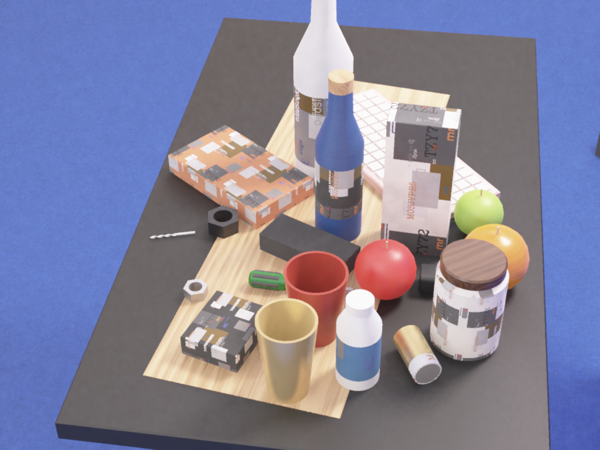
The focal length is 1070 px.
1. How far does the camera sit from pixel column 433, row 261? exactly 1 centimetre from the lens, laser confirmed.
I think there's been a mix-up: it looks like 134 centimetres, not 1 centimetre.
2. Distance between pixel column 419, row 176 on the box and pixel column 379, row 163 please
Around 20.7 centimetres.
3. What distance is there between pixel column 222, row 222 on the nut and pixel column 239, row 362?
Around 23.6 centimetres.
